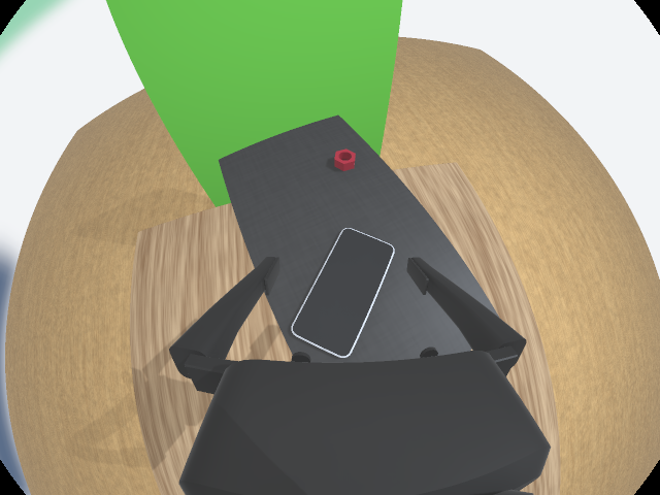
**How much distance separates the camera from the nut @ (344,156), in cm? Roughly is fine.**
approx. 38 centimeters

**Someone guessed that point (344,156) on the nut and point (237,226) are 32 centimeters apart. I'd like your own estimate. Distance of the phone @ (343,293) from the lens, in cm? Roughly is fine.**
approx. 28 centimeters

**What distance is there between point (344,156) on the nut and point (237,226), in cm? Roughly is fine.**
approx. 21 centimeters

